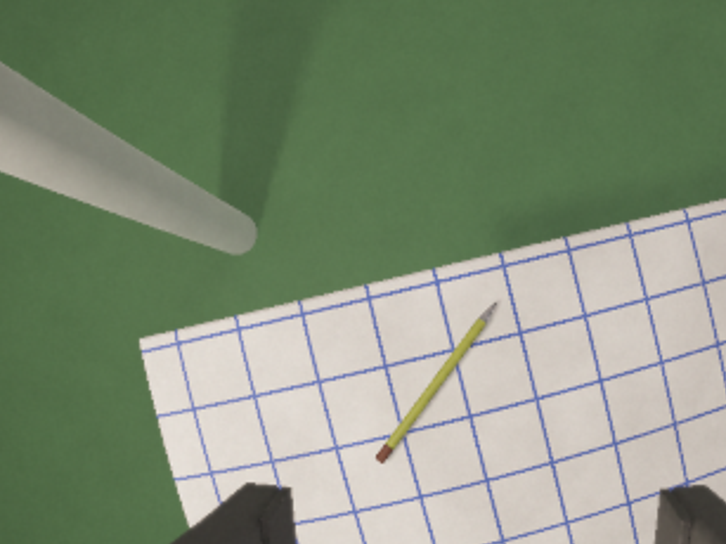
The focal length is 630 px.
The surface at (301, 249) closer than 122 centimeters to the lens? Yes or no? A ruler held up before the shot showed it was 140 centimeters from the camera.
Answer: No
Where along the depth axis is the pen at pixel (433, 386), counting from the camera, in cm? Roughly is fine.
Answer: About 42 centimeters
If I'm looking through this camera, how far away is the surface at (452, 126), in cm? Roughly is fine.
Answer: About 139 centimeters
